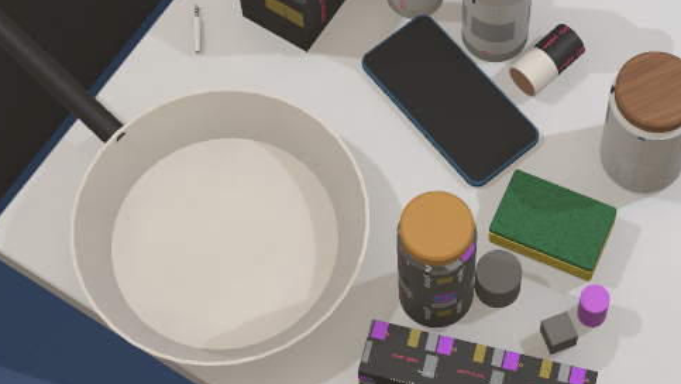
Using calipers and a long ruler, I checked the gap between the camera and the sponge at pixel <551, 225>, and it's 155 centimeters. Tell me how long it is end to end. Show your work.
Distance ≈ 155.0 cm (from the question)
Edges: (499, 203), (603, 245)
Span in pixels = √((603 − 499)² + (245 − 203)²) = 112 px
Focal length ≈ 1900 px
Physical span = distance × span in pixels / focal length = 155.0 × 112 / 1900 = 9.1 cm
